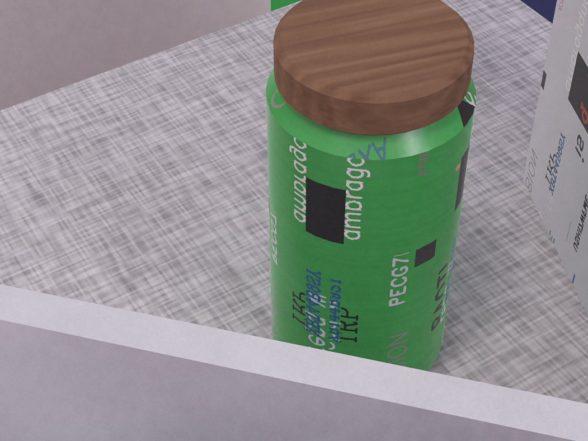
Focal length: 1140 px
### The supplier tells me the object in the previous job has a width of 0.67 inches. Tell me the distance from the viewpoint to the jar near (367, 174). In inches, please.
about 12.6 inches

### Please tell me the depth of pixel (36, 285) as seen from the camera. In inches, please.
about 17.3 inches

